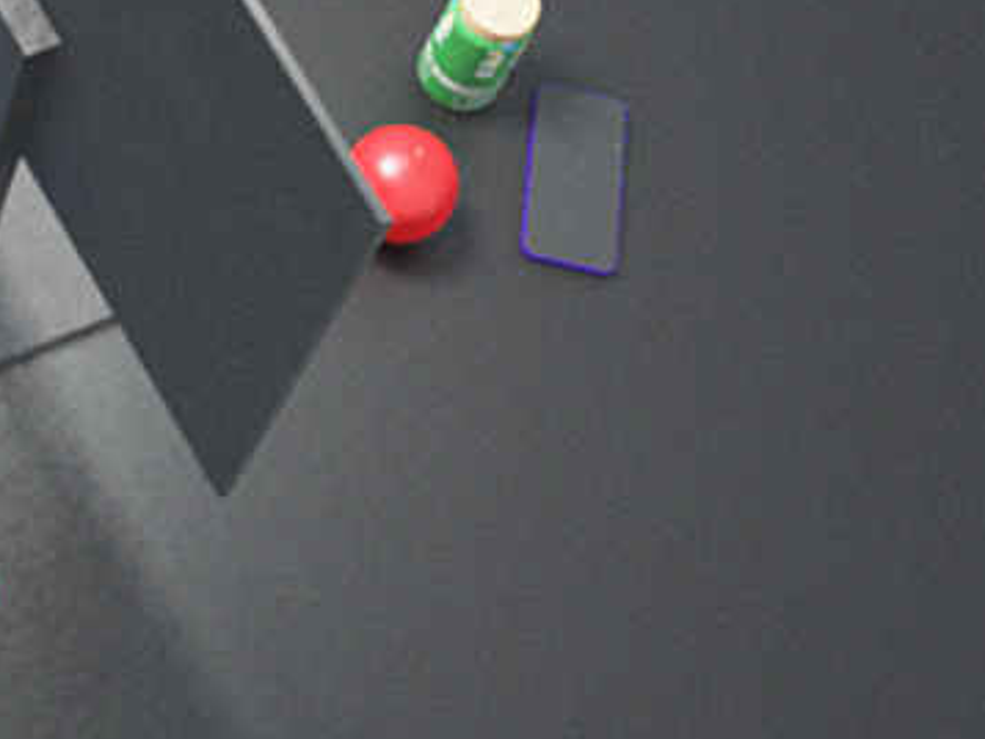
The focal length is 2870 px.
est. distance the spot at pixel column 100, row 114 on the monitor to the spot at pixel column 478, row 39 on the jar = 0.42 m.
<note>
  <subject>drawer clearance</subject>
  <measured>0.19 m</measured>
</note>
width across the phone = 0.07 m.
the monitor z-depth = 1.77 m.
